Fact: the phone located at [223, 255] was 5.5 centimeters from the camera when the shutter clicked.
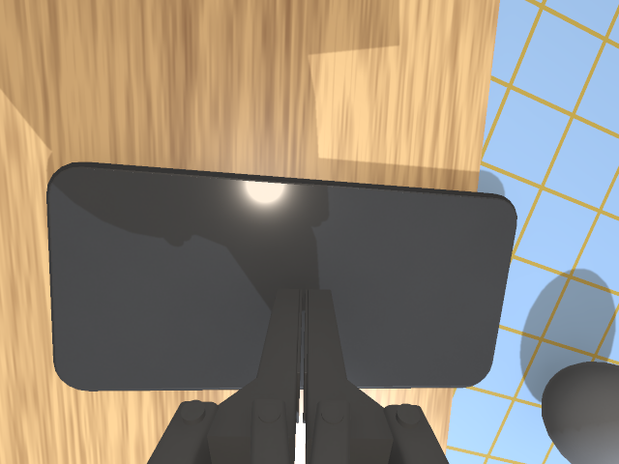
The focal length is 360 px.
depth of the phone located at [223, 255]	5.5 centimeters
